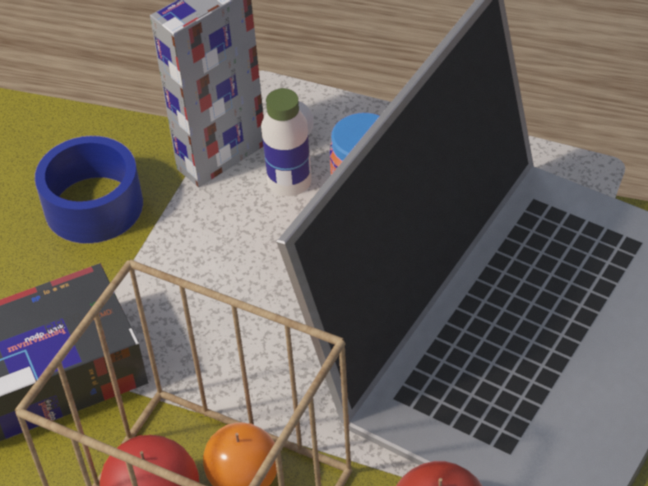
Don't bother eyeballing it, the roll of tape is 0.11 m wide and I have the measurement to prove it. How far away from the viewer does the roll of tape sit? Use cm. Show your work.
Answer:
True size ≈ 11.0 cm (your figure)
Opposite edges: (40, 200), (138, 179)
Size in pixels = sqrt((138 - 40)^2 + (200 - 179)^2) = 100 px
Focal length ≈ 1450 px
Distance from the camera = focal length * true size / size in pixels = 1450 * 11.0 / 100 = 159.5 cm
